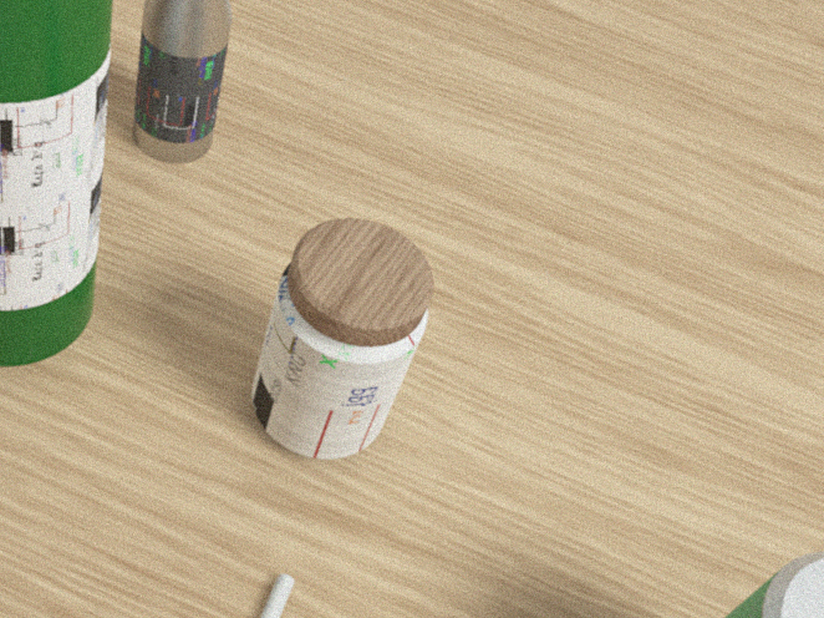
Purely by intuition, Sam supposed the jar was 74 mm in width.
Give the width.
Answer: about 57 mm
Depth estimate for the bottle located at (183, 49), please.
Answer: about 505 mm
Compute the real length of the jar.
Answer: about 105 mm
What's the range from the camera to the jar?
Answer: about 395 mm
